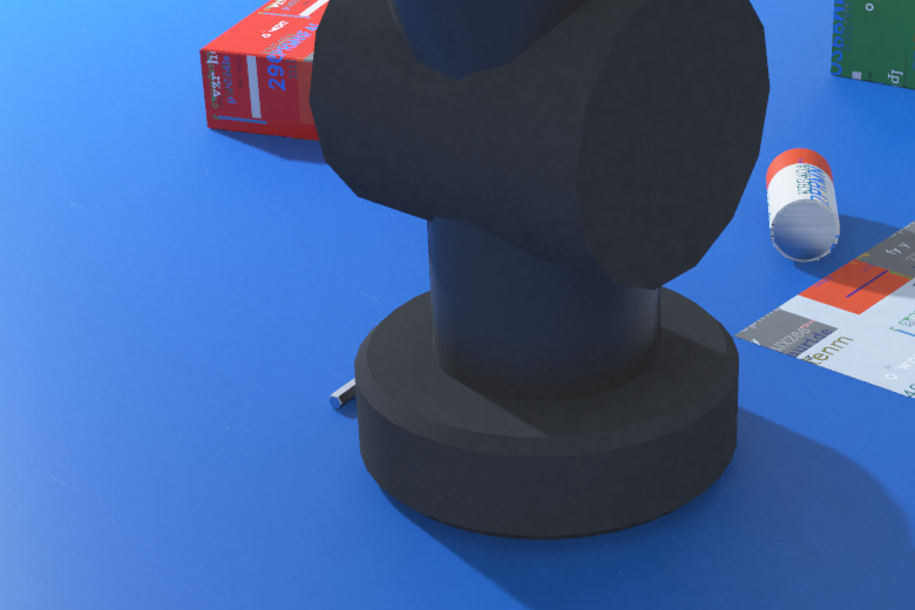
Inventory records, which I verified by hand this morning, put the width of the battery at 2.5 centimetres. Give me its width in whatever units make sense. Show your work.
Actual size = 2.5 cm (as stated)
No estimate is needed, so the answer is 2.5 cm.
